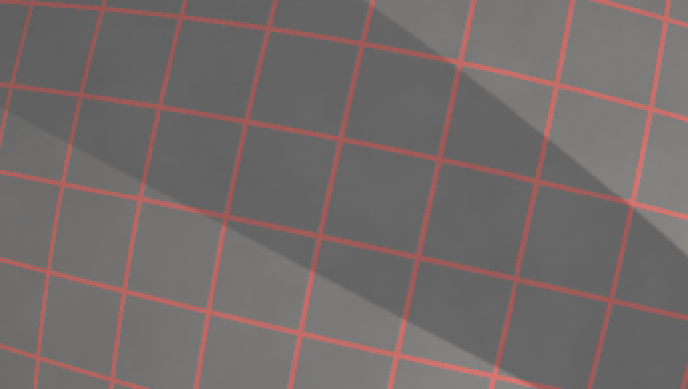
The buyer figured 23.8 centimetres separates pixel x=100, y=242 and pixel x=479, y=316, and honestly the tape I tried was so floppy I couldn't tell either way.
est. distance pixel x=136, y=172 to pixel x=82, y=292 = 8.2 centimetres.
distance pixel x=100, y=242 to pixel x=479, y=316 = 23.1 centimetres.
